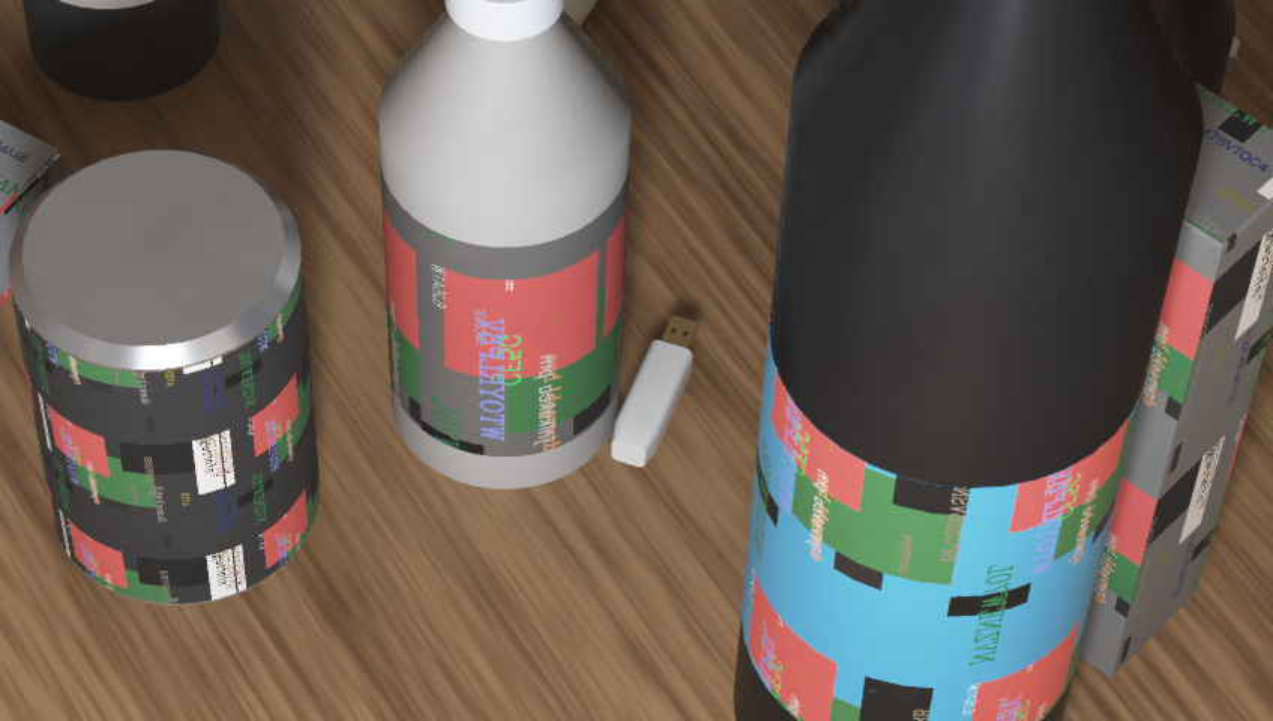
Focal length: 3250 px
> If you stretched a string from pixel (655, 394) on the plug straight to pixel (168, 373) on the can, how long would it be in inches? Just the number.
6.7
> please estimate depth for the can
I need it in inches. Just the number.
31.7
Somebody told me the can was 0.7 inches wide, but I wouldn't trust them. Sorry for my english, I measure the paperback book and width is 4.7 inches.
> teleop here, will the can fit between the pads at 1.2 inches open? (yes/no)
no
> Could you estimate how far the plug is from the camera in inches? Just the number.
36.3
